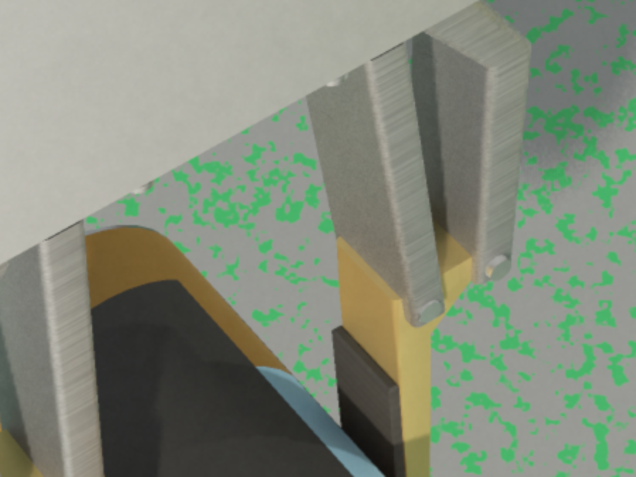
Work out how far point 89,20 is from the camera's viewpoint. 344 millimetres
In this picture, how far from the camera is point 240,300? 652 millimetres
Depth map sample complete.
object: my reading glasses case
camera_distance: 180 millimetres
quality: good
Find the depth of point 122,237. 506 millimetres
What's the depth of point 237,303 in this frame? 651 millimetres
